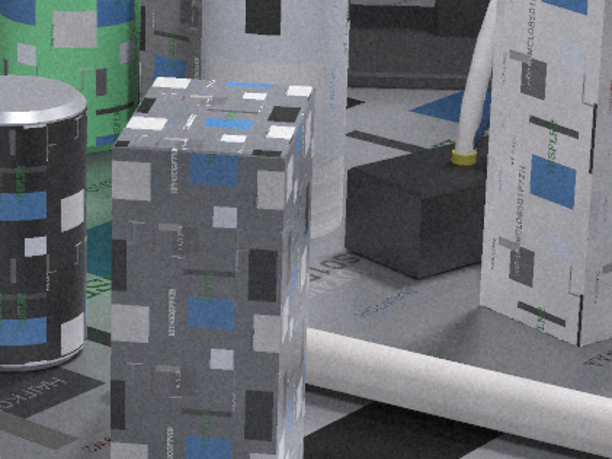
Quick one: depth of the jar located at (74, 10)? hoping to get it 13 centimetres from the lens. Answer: 146 centimetres
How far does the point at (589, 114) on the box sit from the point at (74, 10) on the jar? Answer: 36.9 centimetres
